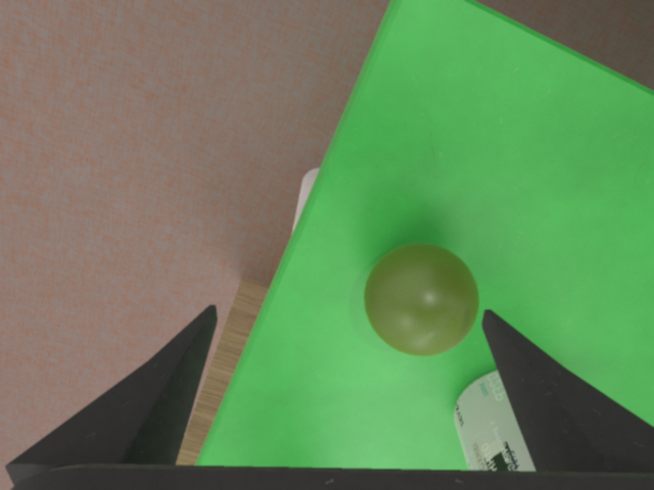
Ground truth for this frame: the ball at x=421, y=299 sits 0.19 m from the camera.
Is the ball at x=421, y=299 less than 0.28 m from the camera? Yes
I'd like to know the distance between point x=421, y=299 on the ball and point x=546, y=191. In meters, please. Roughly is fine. 0.09 m
